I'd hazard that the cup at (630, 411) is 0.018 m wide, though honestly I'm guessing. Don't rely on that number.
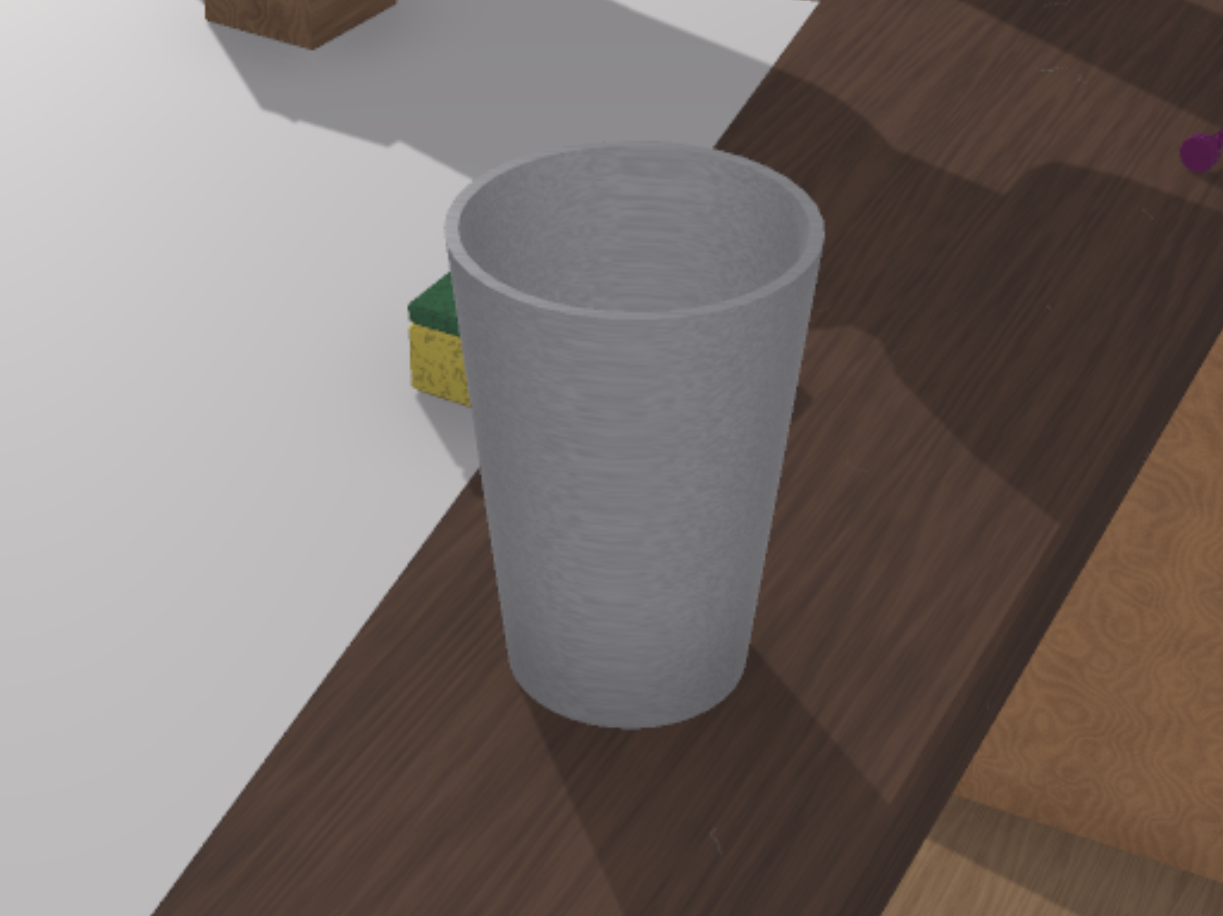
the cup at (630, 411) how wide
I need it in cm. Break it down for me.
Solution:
Distance: about 52.0 cm
Endpoints: (469, 402), (781, 460)
Size in pixels = sqrt((781 - 469)^2 + (460 - 402)^2) = 317 px
Focal length: about 2420 px
Actual size = distance * size in pixels / focal length = 52.0 * 317 / 2420 = 6.8 cm
